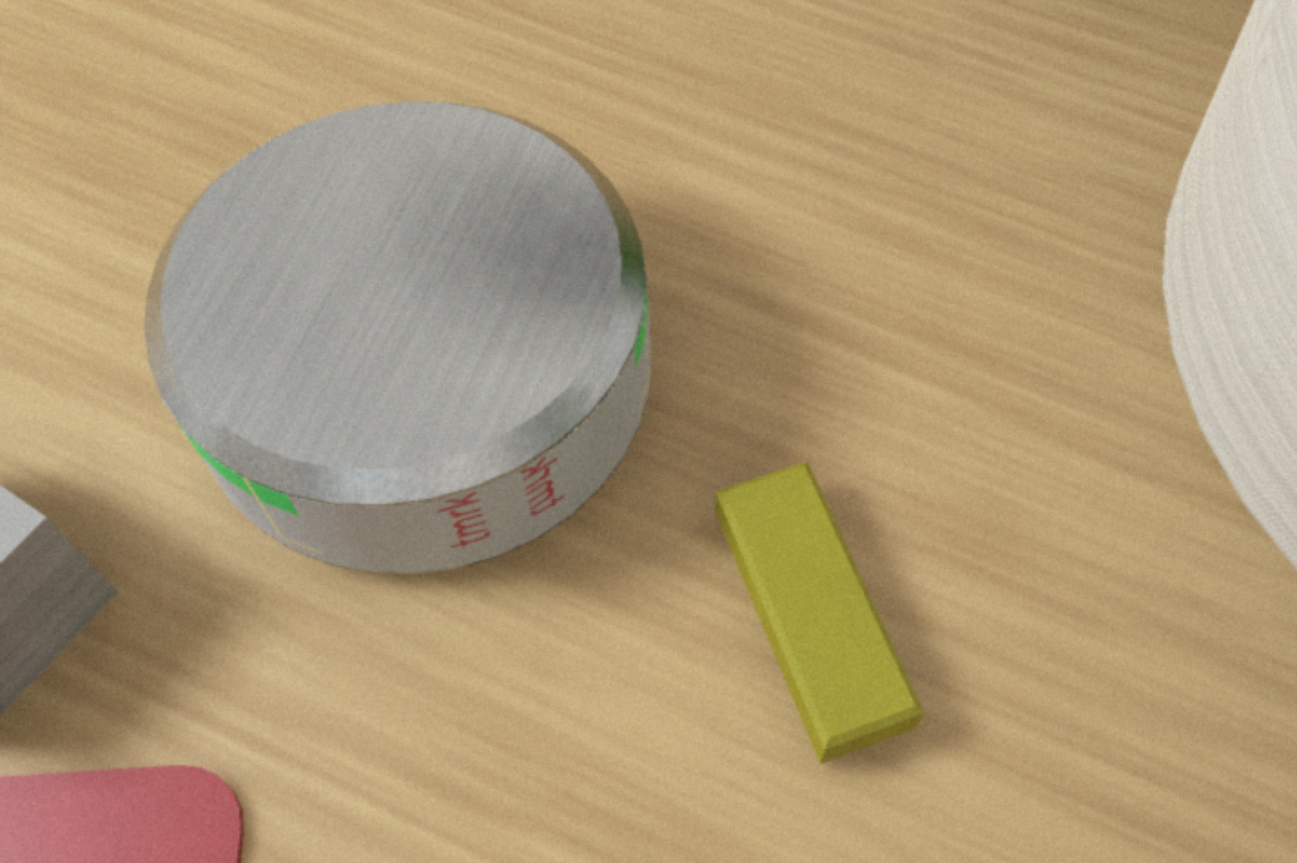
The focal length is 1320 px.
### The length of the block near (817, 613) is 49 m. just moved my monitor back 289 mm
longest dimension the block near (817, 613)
It looks closer to 49 mm, so I'd double-check that 49 m.

